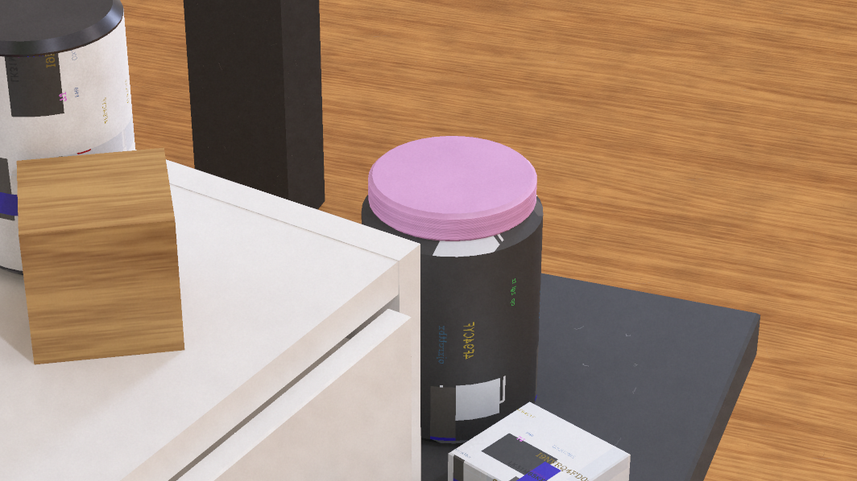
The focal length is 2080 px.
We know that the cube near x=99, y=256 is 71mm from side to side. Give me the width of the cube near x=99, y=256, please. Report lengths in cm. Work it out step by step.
True span ≈ 7.1 cm (given)
Answer: 7.1 cm
